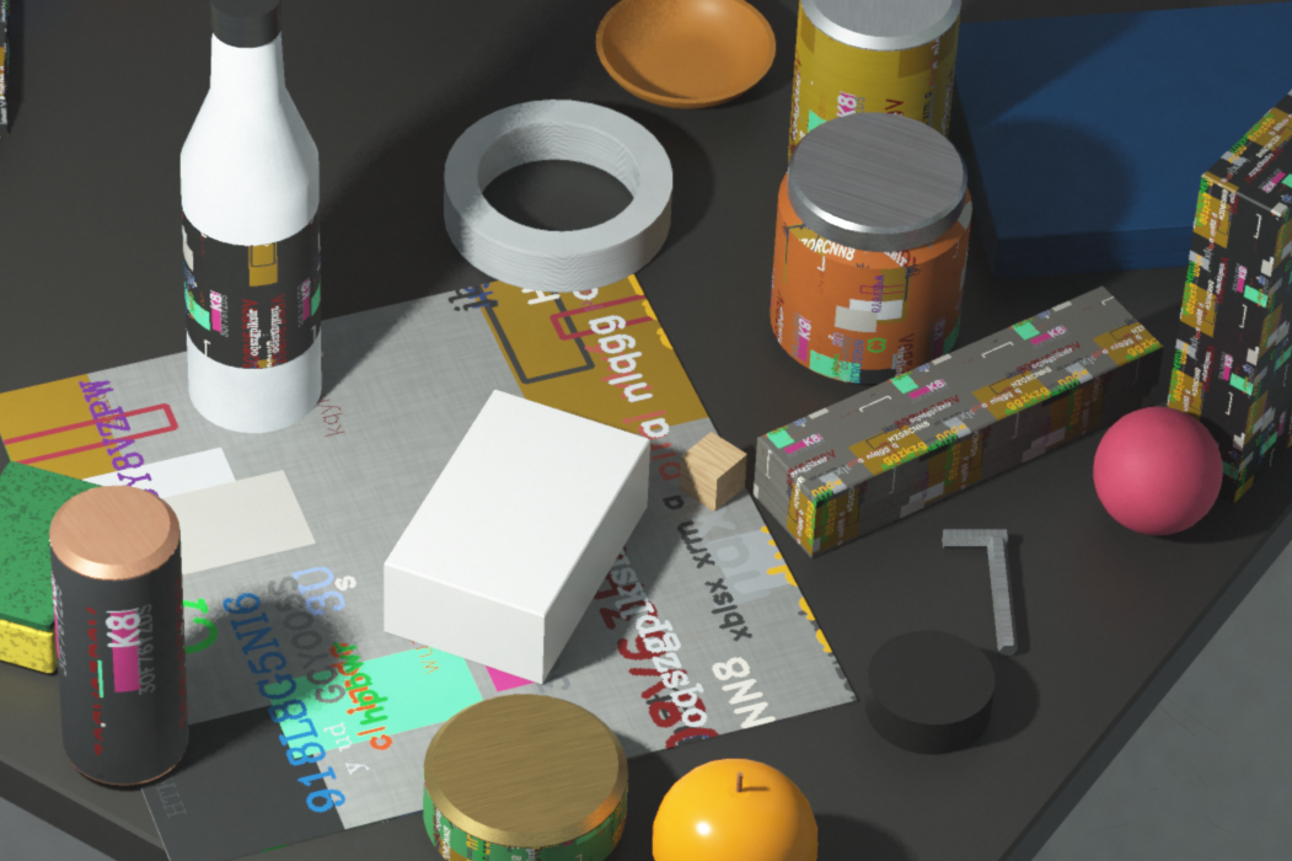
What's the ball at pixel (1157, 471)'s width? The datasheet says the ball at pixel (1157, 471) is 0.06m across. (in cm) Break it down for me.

Real size ~ 6.0 cm (given)
Answer: 6.0 cm
